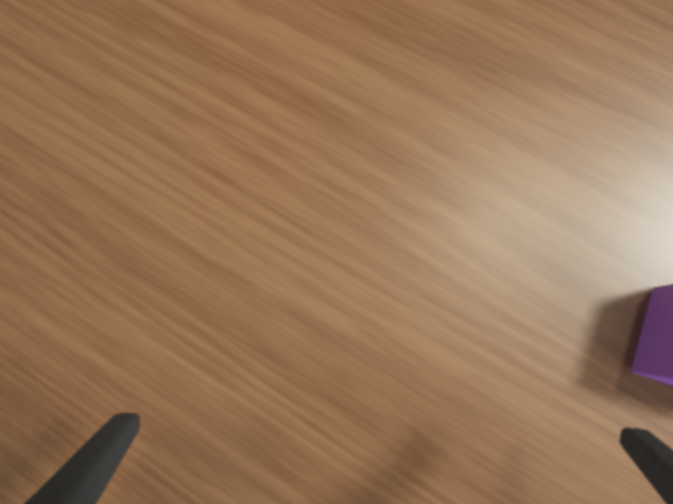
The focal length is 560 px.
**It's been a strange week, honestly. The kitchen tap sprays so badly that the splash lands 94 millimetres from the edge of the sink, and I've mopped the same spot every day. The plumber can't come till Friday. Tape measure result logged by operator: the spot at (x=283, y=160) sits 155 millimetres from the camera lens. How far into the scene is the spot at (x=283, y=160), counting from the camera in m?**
Based on your figure, 0.155 m.

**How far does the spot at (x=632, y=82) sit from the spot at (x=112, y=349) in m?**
Straight line: 0.158 m.

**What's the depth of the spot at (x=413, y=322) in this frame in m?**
0.146 m.

